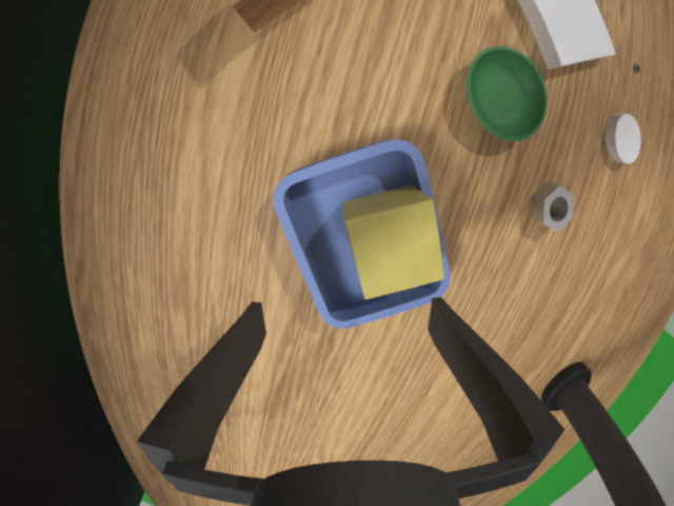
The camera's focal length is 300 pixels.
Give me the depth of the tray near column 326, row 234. 0.249 metres
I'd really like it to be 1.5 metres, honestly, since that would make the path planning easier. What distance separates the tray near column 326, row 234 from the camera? 0.249 metres
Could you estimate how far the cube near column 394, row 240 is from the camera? 0.19 metres
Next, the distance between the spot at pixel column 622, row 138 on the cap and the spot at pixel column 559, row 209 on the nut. 0.119 metres
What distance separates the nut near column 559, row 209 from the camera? 0.234 metres
